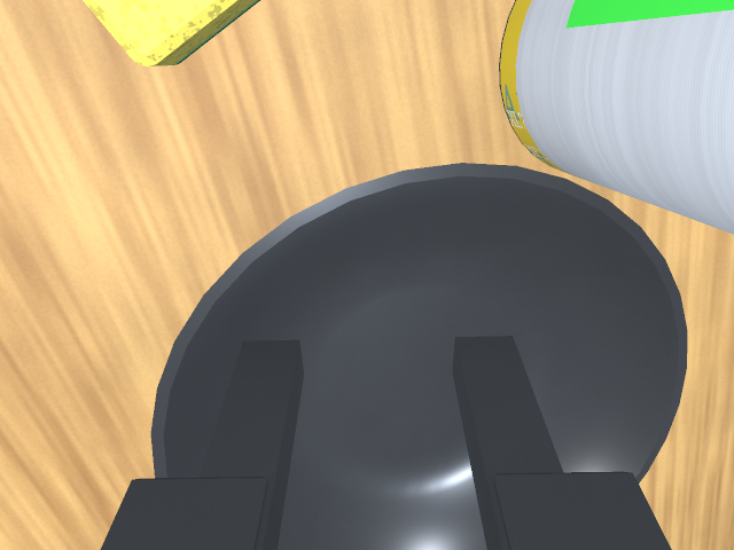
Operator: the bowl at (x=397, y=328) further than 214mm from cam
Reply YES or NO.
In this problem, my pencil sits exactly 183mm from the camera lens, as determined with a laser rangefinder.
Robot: NO
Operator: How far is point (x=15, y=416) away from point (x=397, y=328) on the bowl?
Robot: Roughly 119mm
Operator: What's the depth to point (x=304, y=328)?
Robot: Roughly 155mm
